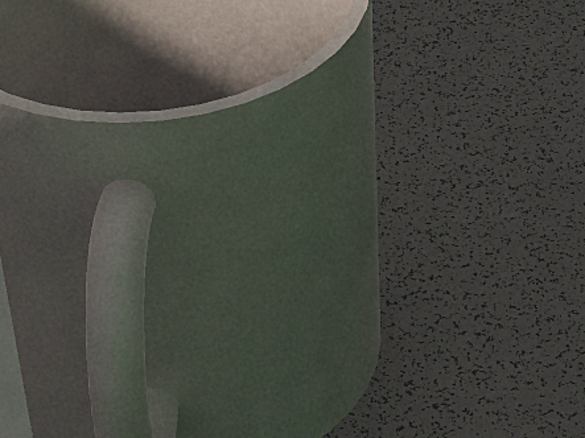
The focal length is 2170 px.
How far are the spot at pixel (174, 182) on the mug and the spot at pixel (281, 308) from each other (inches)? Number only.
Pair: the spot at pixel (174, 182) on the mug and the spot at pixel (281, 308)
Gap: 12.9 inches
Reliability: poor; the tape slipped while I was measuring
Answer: 1.6
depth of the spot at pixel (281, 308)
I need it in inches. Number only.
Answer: 16.6
